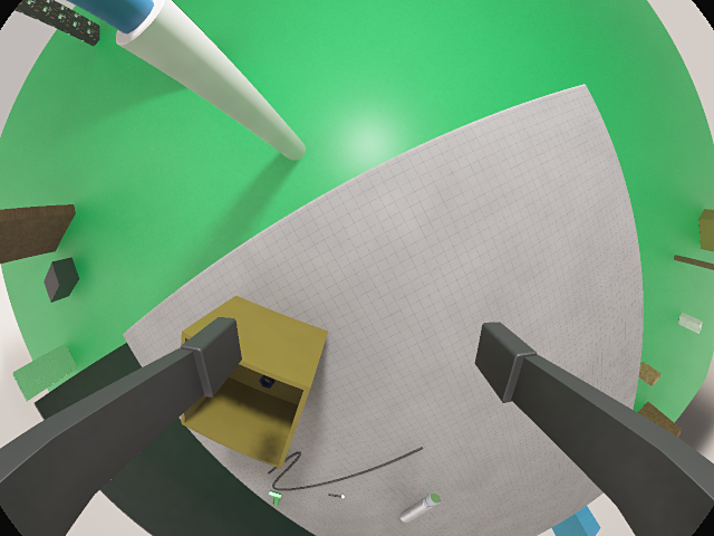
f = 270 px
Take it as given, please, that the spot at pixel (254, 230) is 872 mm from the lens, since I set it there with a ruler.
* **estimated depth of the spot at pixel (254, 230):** 872 mm
